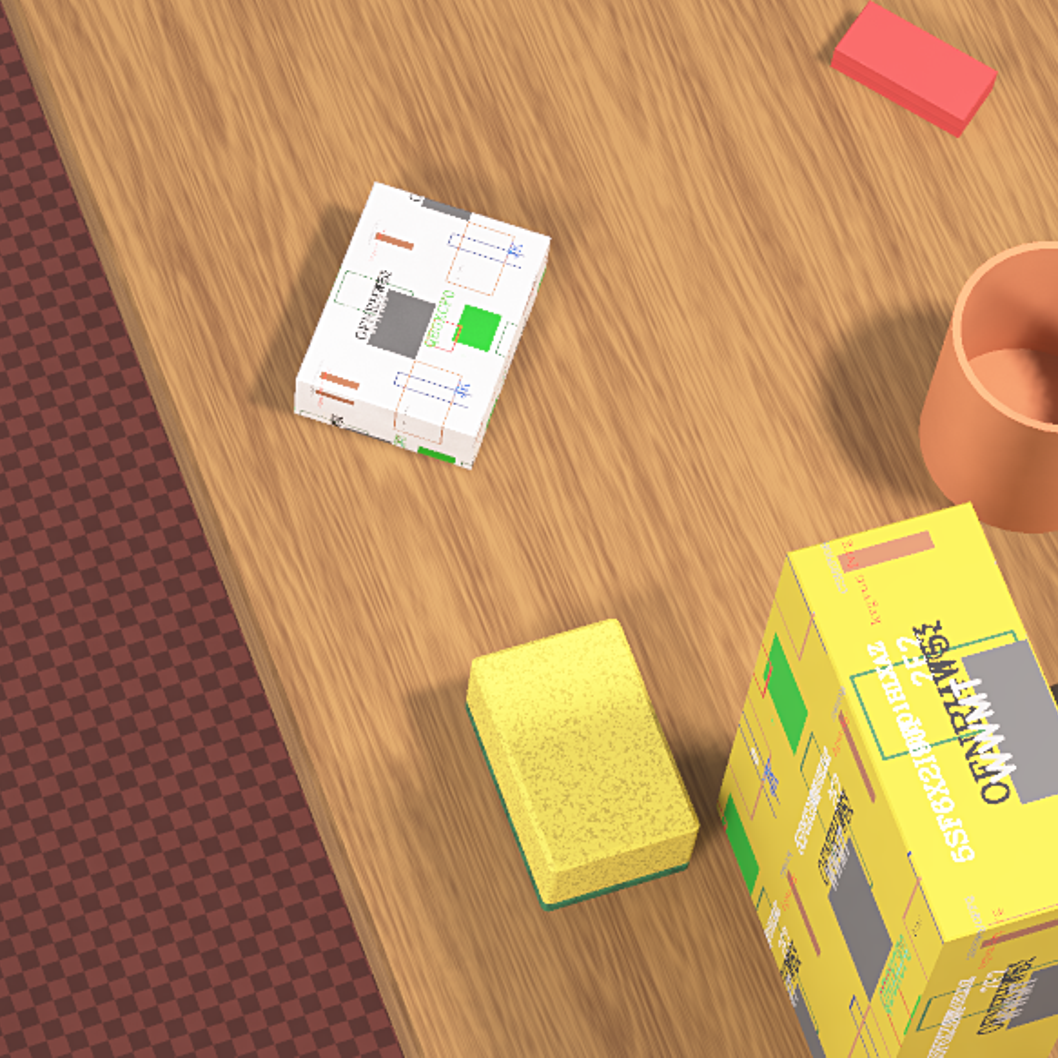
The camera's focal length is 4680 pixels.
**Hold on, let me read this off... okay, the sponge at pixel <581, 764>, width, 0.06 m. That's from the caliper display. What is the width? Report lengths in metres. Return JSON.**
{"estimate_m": 0.06}

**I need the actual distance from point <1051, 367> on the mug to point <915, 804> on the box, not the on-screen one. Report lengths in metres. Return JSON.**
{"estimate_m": 0.34}

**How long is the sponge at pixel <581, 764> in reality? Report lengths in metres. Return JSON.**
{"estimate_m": 0.09}

